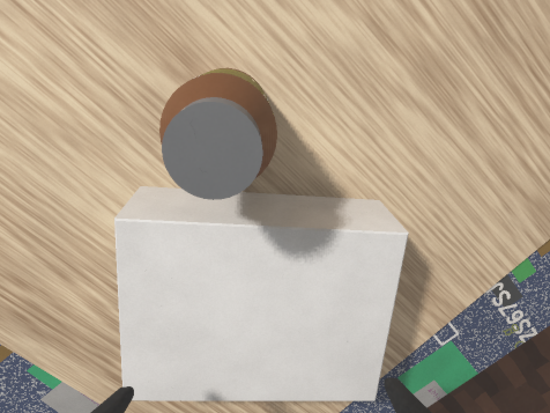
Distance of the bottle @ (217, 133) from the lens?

12.6 cm

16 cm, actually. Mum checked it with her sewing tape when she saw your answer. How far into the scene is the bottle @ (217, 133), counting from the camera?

16 cm

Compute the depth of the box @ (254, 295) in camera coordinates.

25.5 cm

